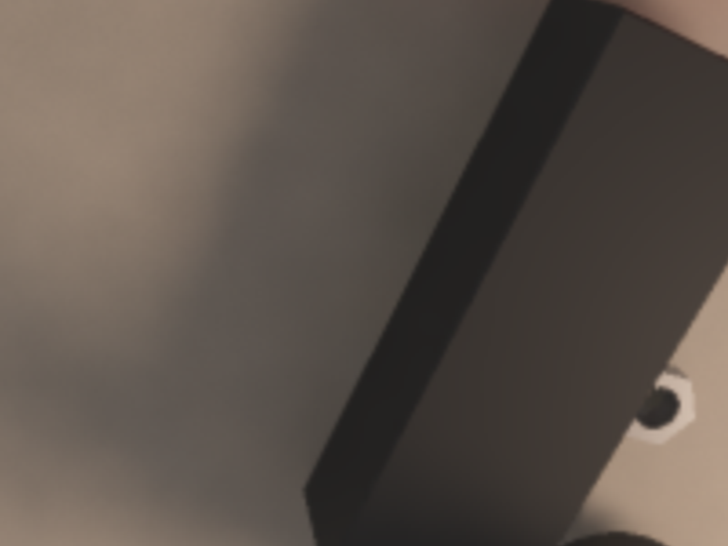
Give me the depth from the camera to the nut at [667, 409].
about 267 millimetres
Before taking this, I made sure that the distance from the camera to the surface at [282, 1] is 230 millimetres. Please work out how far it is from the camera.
230 millimetres
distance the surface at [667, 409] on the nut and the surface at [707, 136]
about 77 millimetres
